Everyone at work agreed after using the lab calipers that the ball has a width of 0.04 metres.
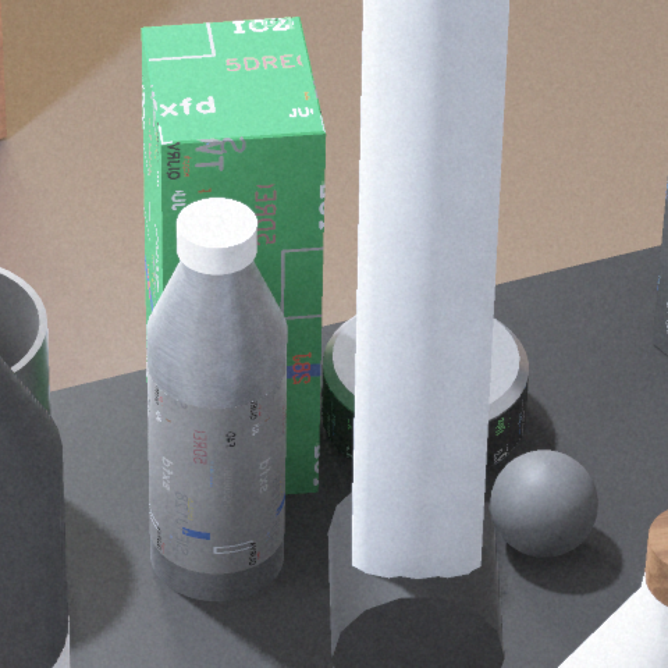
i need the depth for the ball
1.47 metres

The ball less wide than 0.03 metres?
no

